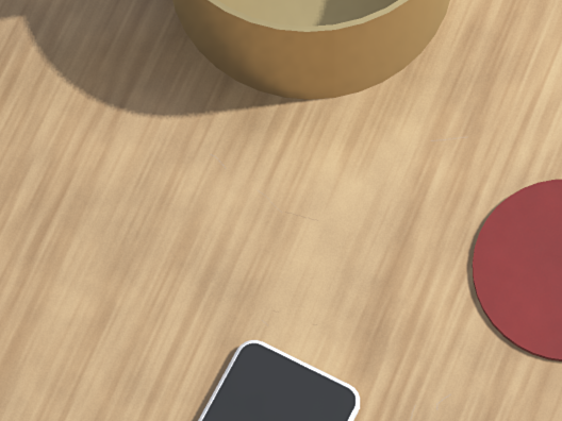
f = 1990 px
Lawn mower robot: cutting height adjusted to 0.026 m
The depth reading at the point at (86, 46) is 1.134 m.
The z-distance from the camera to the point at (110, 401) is 1.062 m.
